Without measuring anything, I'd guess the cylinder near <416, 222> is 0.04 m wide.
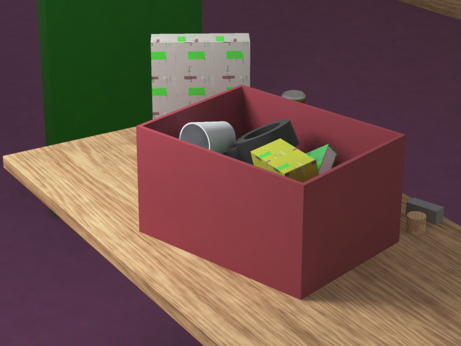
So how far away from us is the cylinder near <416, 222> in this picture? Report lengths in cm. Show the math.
True size ≈ 3.8 cm
Edge pixels: (406, 222), (425, 223)
Size in the image = √((425 - 406)² + (223 - 222)²) = 19 px
Focal length ≈ 1290 px
Depth = focal length · true size / size in the image = 1290 · 3.8 / 19 = 258.0 cm
